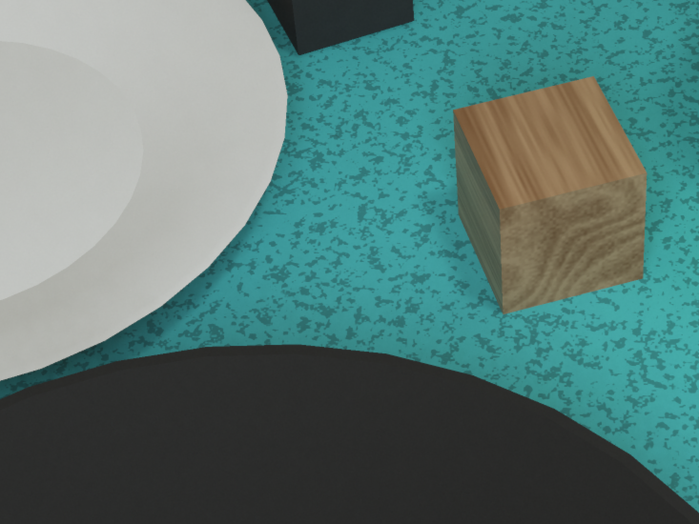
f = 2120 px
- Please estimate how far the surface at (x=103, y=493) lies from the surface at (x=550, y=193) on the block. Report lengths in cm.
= 13.2
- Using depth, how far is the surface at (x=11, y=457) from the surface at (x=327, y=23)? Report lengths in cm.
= 19.2
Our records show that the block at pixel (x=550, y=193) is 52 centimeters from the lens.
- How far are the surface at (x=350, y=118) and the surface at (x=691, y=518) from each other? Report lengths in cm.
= 19.8
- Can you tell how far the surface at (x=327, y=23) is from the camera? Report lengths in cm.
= 61.5
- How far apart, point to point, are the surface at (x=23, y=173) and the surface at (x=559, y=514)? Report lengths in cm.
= 20
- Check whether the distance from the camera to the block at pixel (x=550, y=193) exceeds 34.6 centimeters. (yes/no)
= Yes.
